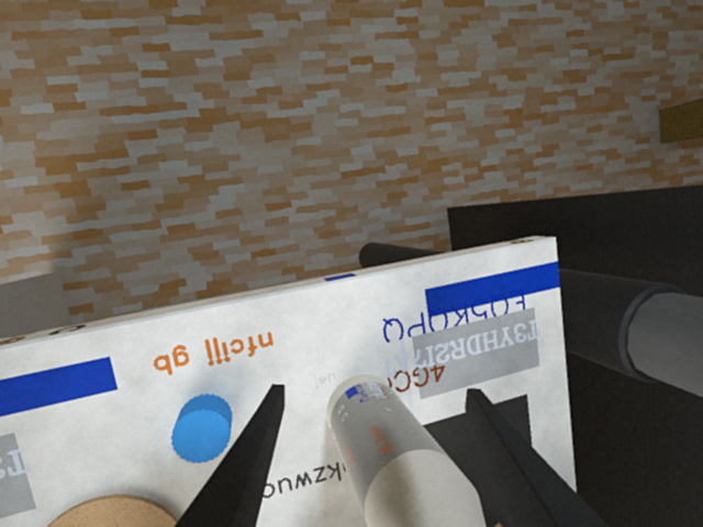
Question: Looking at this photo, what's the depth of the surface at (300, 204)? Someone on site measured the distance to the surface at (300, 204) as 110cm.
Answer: It's 110cm.

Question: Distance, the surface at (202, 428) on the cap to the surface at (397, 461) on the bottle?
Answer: 13.1cm

